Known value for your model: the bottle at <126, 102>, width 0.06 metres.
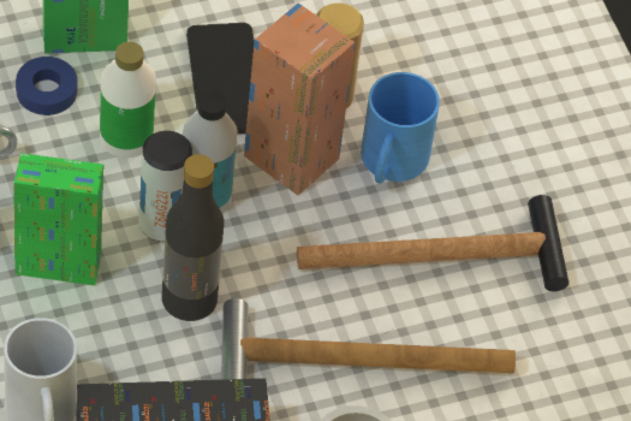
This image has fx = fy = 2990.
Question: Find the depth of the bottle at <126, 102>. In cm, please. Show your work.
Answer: True size = 6.0 cm, as given
Endpoints: (101, 98), (154, 100)
Apparent size = sqrt((154 - 101)^2 + (100 - 98)^2) = 53 px
Distance = focal length * true size / apparent size = 2990 * 6.0 / 53 = 338.5 cm
